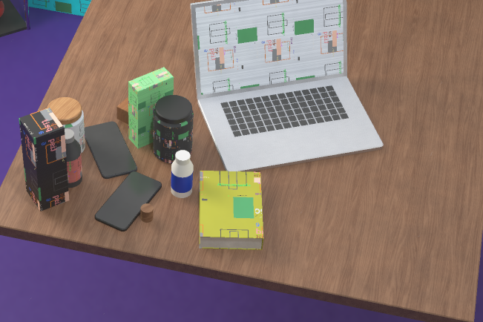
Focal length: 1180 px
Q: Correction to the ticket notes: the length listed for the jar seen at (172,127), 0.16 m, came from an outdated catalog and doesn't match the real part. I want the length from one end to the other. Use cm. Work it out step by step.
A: Depth ≈ 246.6 cm
Opposite edges: (171, 163), (174, 95)
Size in pixels = sqrt((174 - 171)^2 + (163 - 95)^2) = 68 px
Real size = depth * size in pixels / focal length = 246.6 * 68 / 1180 = 14.2 cm
